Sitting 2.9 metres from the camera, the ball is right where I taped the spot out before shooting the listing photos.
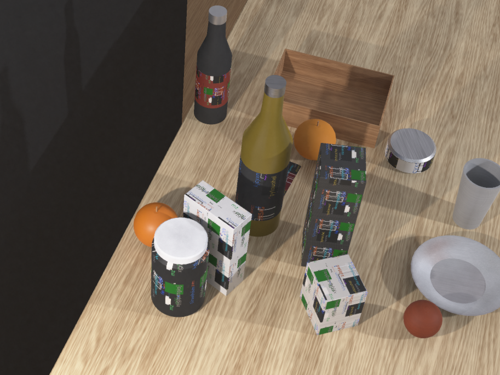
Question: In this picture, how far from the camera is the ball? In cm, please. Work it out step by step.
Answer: Depth = 290.0 cm (given)
So the depth is 290.0 cm.
